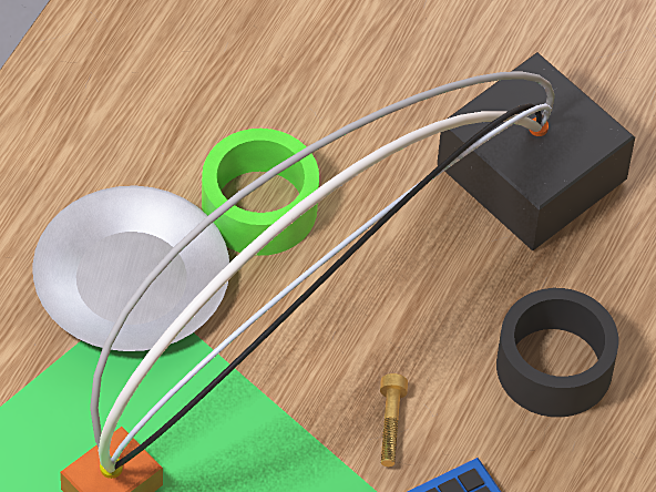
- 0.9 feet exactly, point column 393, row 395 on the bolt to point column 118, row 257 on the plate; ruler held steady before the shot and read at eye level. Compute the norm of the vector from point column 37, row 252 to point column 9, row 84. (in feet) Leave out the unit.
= 0.6
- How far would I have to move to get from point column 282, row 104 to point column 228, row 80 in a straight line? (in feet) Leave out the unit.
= 0.2
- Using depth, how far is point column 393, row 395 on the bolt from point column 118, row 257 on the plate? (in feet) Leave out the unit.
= 0.9
